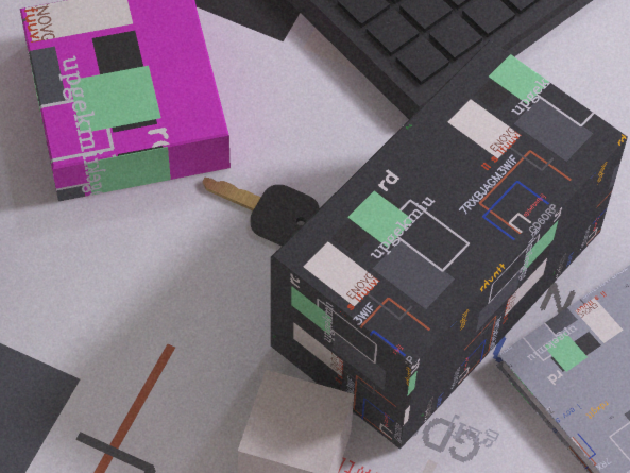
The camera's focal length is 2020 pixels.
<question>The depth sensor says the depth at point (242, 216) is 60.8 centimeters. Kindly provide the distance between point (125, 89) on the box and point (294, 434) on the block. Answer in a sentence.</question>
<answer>I get 12.5 centimeters.</answer>
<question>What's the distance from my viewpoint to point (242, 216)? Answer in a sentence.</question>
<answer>It's 60.8 centimeters, as stated.</answer>
